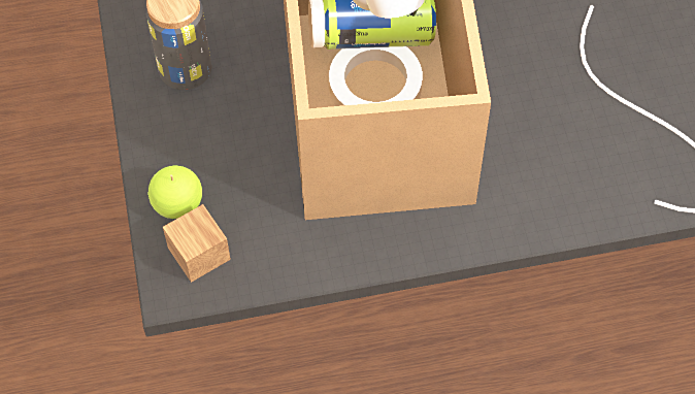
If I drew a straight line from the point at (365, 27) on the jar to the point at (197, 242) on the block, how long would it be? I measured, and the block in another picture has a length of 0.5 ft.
approximately 1.1 ft

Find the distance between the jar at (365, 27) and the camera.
approximately 5.6 ft

